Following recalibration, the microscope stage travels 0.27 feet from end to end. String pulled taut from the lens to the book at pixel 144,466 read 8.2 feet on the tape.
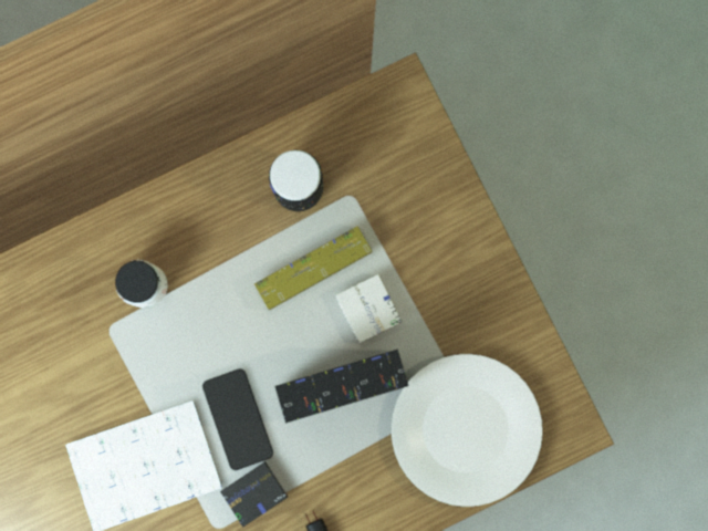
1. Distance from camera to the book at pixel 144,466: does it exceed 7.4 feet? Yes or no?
Yes
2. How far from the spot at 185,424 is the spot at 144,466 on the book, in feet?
0.4 feet
